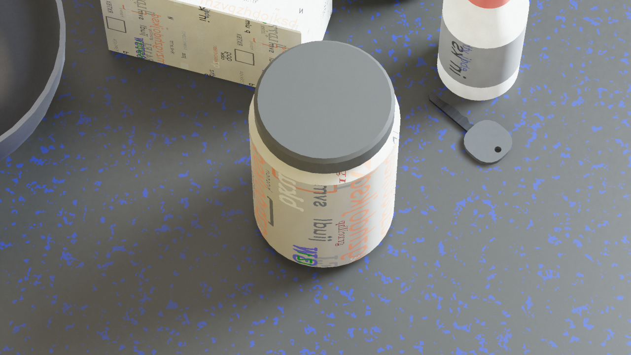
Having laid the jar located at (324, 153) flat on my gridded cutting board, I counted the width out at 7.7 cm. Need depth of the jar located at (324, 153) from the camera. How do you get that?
Actual span ≈ 7.7 cm (given)
Edges: (250, 154), (397, 154)
Span in pixels = 397 − 250 = 147 px
Focal length ≈ 2100 px
Depth = focal length × actual span / span in pixels = 2100 × 7.7 / 147 = 110.0 cm
